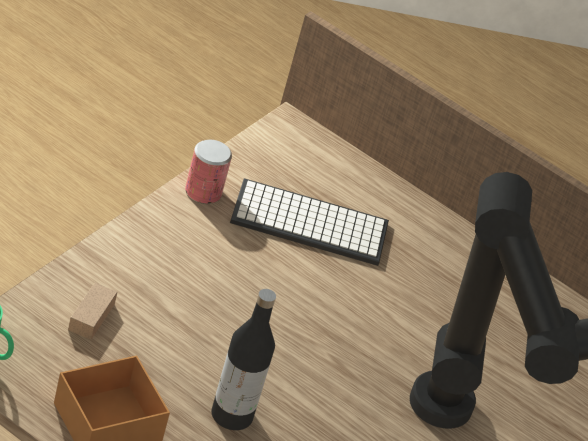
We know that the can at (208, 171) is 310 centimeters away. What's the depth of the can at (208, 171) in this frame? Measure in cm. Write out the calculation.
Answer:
Distance from the camera = 310.0 cm (your figure)
Answer: 310.0 cm
